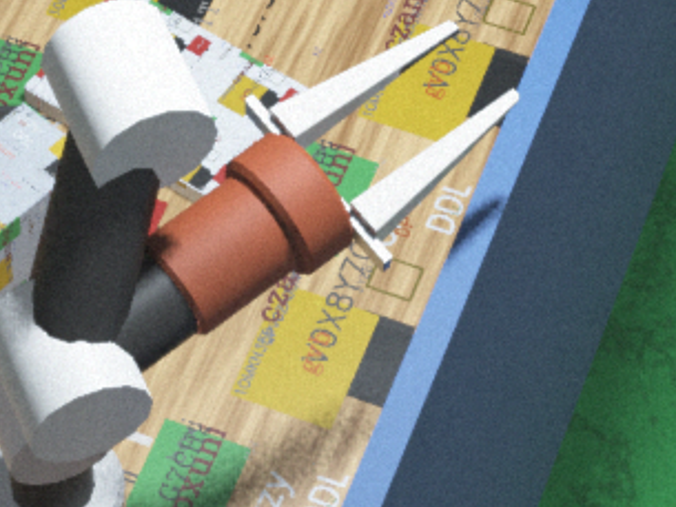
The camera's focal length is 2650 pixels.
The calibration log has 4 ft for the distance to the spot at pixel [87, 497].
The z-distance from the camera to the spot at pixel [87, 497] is 4 ft.
